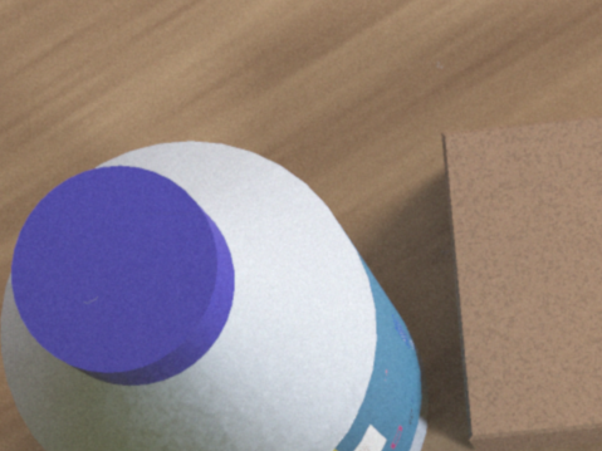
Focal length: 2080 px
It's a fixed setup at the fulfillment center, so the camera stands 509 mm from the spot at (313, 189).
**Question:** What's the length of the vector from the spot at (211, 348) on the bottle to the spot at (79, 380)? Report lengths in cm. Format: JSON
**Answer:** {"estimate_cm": 2.5}

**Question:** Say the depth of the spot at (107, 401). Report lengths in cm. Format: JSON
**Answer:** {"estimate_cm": 36.2}

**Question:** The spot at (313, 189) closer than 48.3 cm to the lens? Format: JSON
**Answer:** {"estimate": false}

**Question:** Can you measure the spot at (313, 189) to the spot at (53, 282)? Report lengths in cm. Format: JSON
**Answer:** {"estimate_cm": 17.3}

